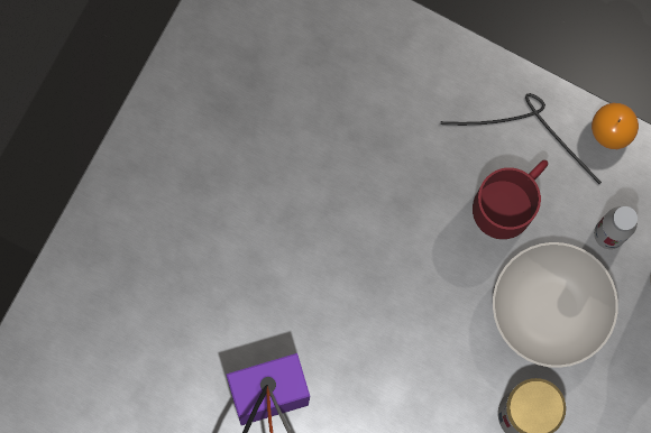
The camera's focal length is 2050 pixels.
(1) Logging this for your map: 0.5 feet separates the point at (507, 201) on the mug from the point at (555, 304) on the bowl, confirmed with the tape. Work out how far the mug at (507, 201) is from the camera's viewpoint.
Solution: 9 feet
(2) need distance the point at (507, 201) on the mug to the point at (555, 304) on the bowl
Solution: 0.5 feet
